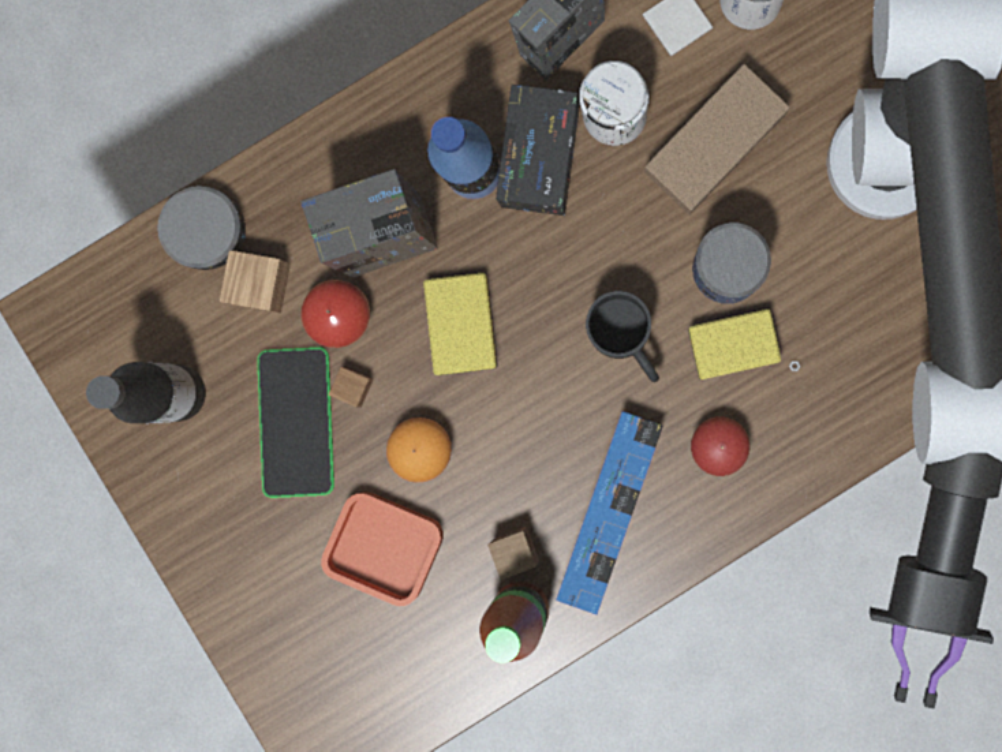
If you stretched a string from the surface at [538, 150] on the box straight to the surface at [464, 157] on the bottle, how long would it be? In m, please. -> approximately 0.12 metres
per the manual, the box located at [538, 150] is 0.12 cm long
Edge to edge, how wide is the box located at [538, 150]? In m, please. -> approximately 0.07 metres
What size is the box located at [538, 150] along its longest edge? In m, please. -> It looks closer to 0.12 metres, so I'd double-check that 0.12 cm.
